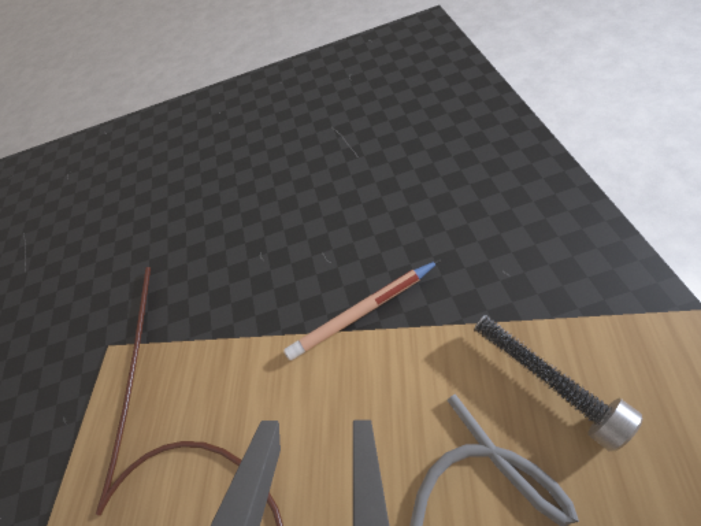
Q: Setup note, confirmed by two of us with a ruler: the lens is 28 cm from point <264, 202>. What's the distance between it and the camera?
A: 28 cm
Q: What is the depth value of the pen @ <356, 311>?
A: about 21.1 cm
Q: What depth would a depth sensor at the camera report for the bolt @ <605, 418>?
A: about 15.6 cm
